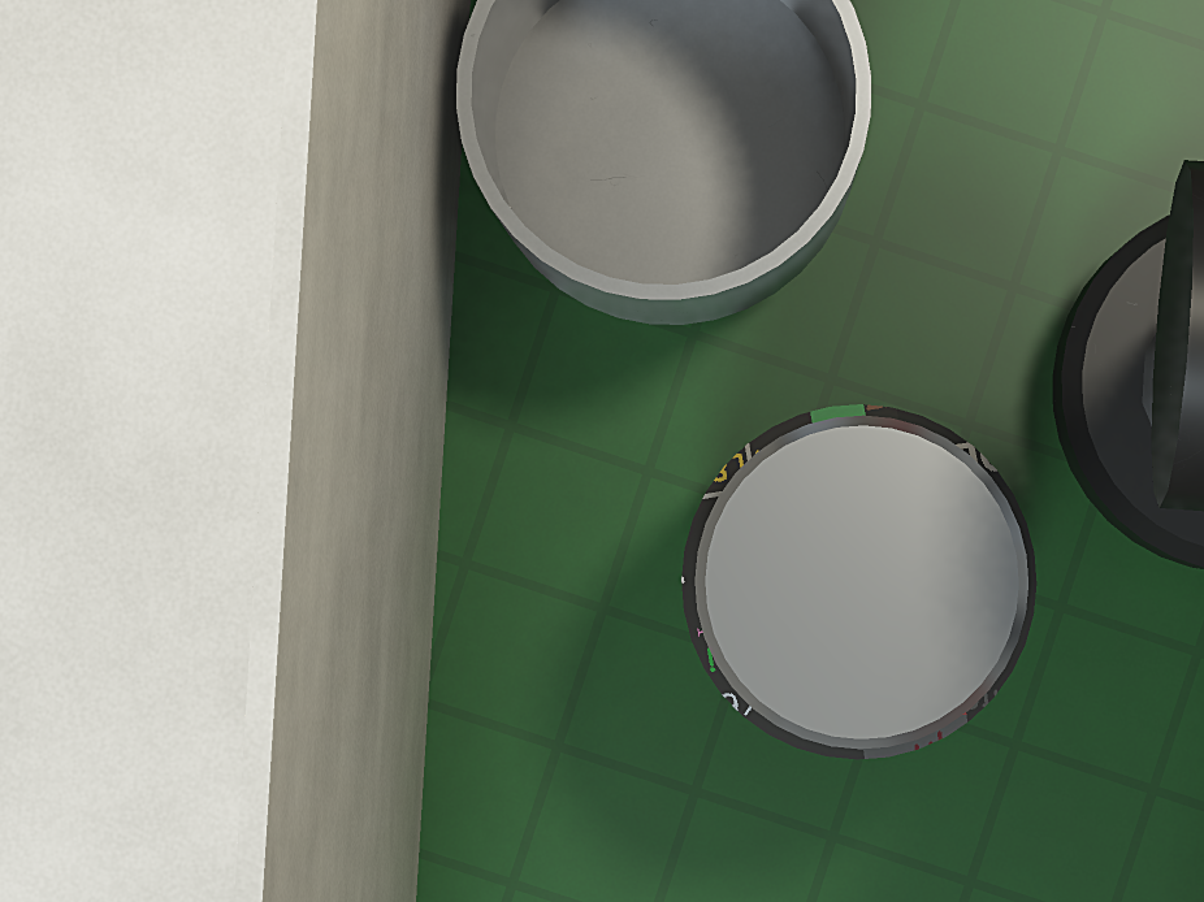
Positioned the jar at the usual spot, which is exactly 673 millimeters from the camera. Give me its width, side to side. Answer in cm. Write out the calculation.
Depth = 67.3 cm (given)
Edges: (733, 456), (984, 706)
Size in pixels = sqrt((984 - 733)**2 + (706 - 456)**2) = 354 px
Focal length ~ 4420 px
Physical size = depth * size in pixels / focal length = 67.3 * 354 / 4420 = 5.4 cm
